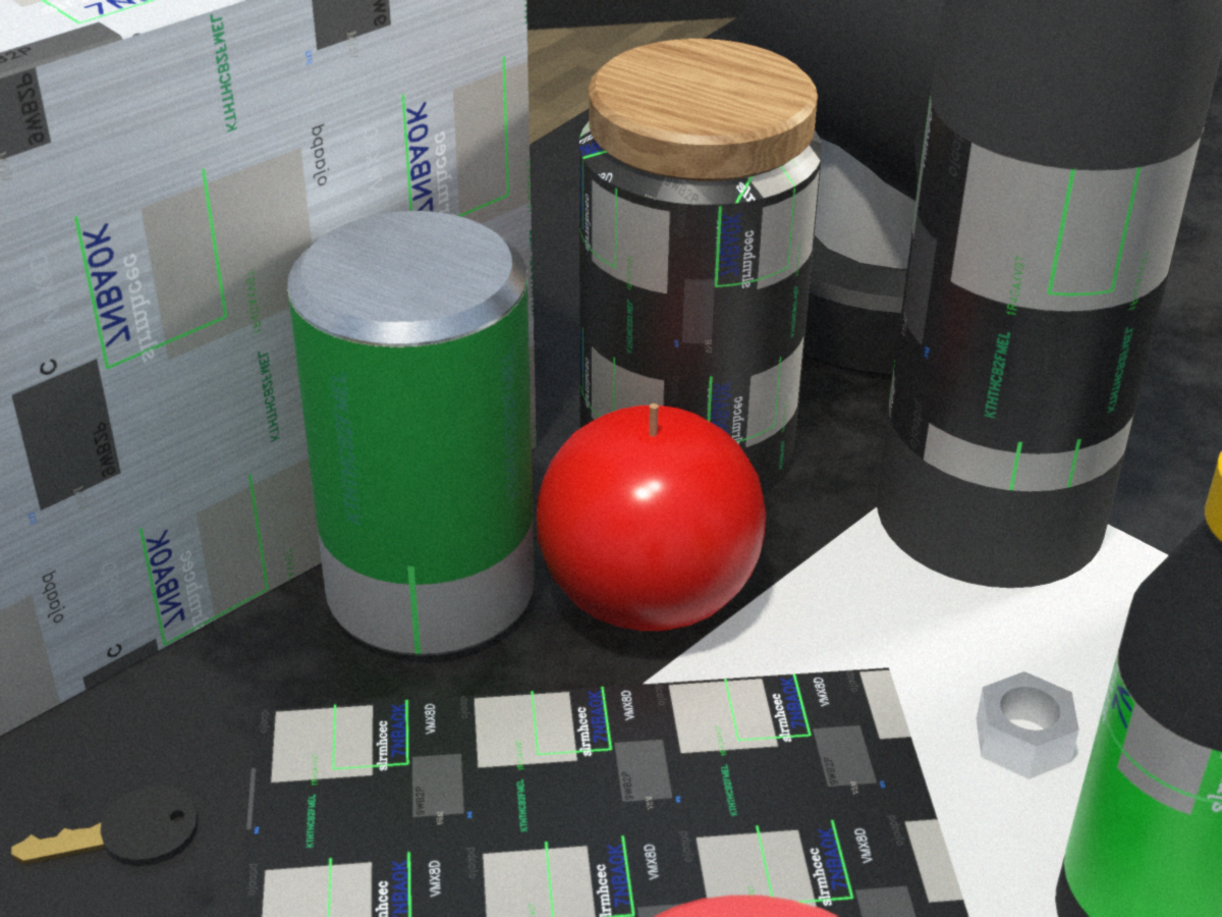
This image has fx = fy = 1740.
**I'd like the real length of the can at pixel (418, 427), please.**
13.2 cm.

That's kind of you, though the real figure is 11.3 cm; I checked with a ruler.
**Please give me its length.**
11.3 cm.

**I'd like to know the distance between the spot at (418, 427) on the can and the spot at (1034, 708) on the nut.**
16.8 cm.

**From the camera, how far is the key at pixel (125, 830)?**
40.4 cm.

